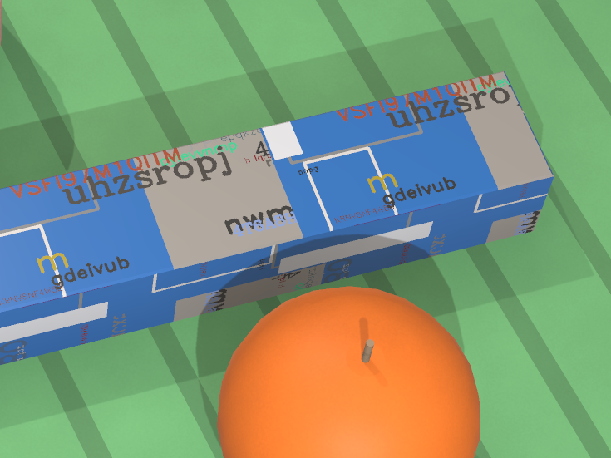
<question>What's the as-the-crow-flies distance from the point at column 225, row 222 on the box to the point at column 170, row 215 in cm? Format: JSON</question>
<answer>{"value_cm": 1.8}</answer>
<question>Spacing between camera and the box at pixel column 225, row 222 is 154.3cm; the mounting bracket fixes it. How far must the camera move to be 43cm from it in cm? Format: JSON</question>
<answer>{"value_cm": 111.3}</answer>
